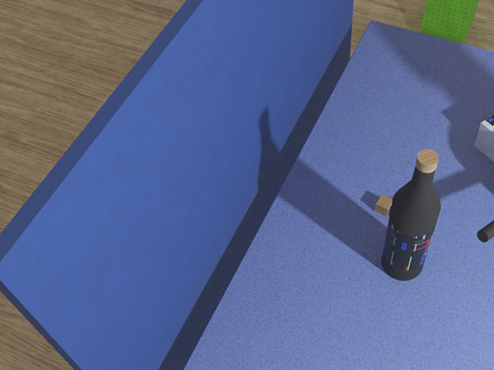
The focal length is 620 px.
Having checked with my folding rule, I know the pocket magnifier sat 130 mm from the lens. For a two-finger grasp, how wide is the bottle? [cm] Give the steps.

Distance from the camera ≈ 95.9 cm
Endpoints: (391, 207), (436, 221)
Size in pixels = √((436 − 391)² + (221 − 207)²) = 47 px
Actual size = distance from the camera × size in pixels / focal length = 95.9 × 47 / 620 = 7.3 cm
